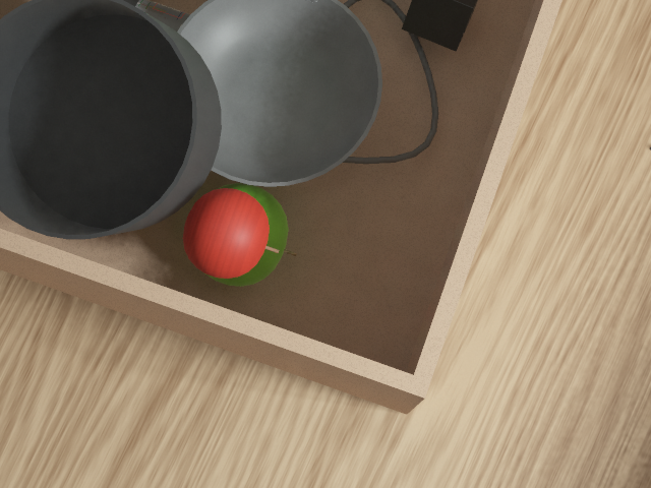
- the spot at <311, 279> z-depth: 124 centimeters.
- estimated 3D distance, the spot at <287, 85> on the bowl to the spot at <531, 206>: 22 centimeters.
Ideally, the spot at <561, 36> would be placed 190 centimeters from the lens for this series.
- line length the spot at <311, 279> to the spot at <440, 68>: 20.2 centimeters.
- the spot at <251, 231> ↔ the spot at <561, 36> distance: 33.8 centimeters.
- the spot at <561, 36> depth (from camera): 127.5 centimeters.
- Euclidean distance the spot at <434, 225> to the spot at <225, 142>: 18.4 centimeters.
